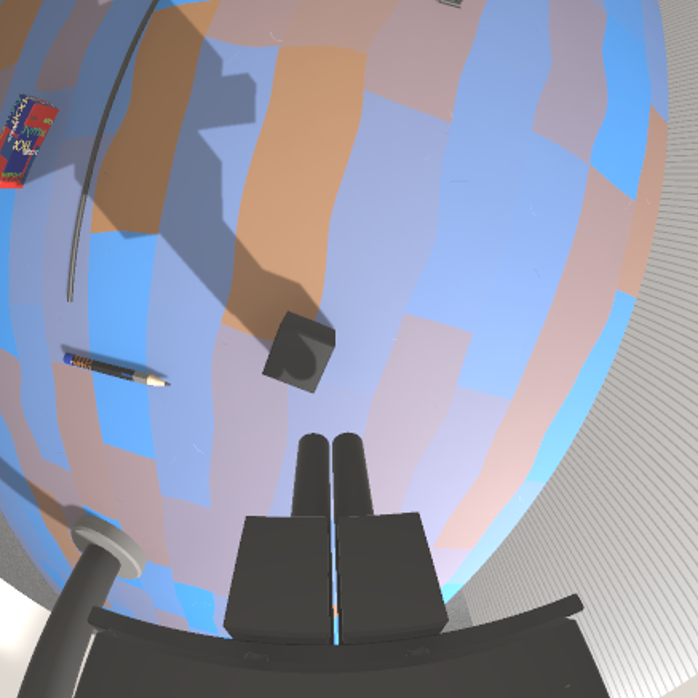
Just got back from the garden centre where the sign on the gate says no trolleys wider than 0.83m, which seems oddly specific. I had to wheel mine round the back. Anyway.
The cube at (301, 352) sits 0.151m from the camera.
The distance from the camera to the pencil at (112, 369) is 0.171m.
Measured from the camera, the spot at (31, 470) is 0.211m away.
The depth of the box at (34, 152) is 0.118m.
